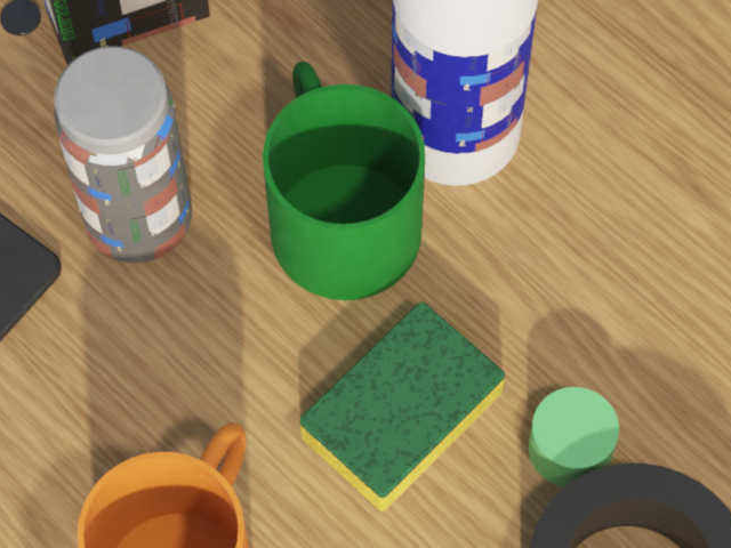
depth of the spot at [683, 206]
125.6 cm.

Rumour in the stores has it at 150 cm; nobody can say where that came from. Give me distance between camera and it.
125.6 cm.

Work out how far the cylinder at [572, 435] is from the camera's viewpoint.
116.4 cm.

